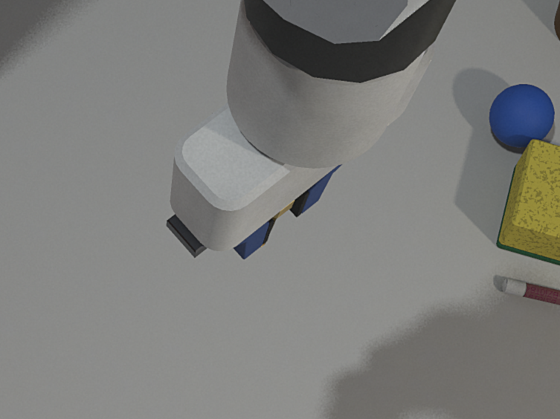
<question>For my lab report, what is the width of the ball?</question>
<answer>4.2 cm</answer>
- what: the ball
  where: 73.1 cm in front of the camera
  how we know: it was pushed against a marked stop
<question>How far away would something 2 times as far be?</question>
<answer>146.2 cm</answer>
